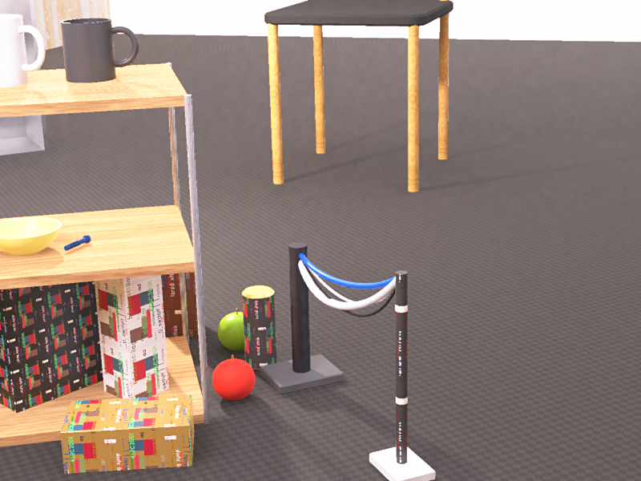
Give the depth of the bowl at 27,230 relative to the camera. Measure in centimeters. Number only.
167
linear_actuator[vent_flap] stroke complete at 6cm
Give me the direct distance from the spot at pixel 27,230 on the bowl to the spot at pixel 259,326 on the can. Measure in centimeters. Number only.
40
